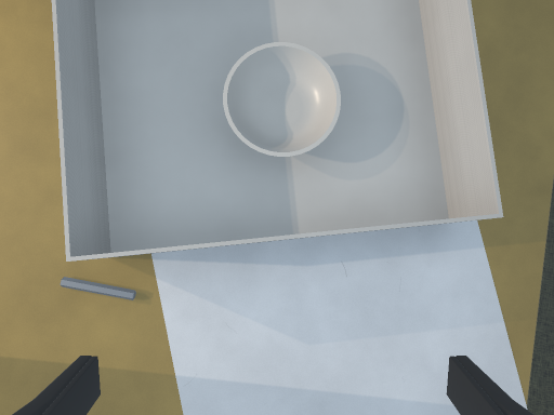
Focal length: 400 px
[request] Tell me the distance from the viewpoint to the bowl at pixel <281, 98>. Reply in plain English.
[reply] The depth is 11.8 in.
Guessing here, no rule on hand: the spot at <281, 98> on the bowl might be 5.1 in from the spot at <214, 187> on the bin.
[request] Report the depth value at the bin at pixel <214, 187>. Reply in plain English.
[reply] The bin at pixel <214, 187> sits about 11.7 in away.
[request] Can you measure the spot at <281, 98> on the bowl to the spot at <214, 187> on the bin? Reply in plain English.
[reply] Just about 3.3 in.
